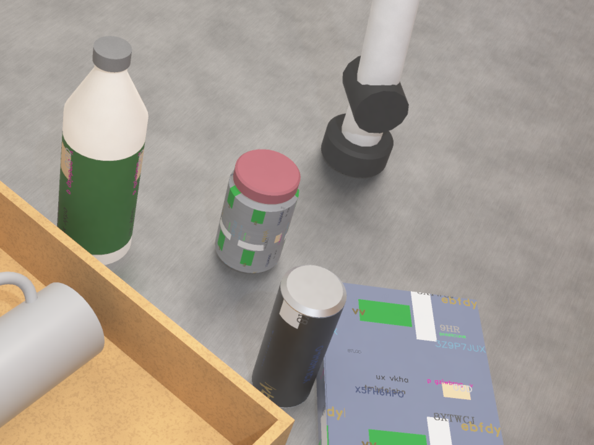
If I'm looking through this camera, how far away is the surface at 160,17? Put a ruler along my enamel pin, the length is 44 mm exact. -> approx. 1188 mm
